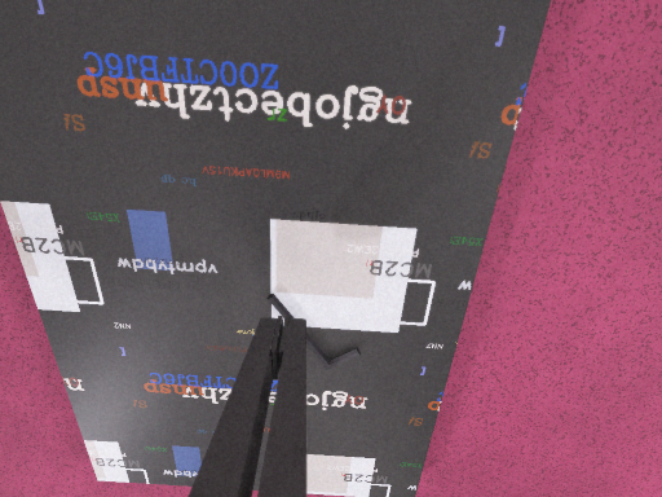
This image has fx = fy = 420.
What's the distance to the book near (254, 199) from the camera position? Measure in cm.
13.4 cm
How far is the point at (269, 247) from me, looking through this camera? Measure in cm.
14.3 cm
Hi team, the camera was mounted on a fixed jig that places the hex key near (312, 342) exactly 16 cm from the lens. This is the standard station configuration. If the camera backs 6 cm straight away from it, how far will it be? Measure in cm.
22 cm
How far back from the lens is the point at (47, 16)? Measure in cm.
11.1 cm
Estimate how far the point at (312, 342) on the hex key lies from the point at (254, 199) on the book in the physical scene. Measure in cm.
6 cm
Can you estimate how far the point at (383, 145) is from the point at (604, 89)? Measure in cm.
6.9 cm
